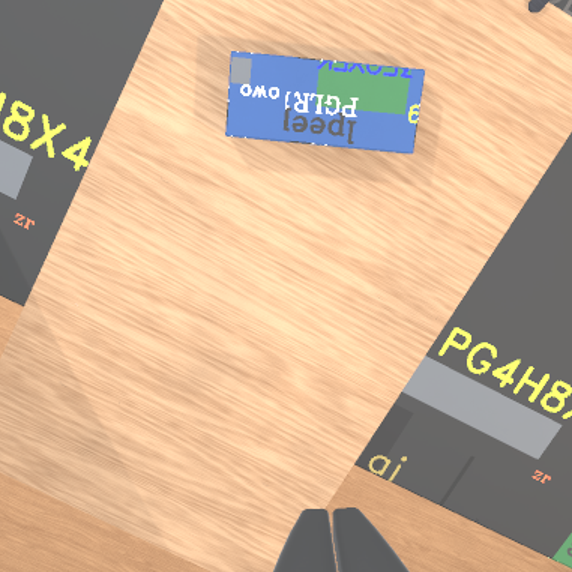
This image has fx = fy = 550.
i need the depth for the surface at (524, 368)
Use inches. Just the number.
14.7
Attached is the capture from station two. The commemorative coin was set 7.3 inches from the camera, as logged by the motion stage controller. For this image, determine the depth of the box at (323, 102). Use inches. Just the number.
12.3
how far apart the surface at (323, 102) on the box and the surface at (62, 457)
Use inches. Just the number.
11.8
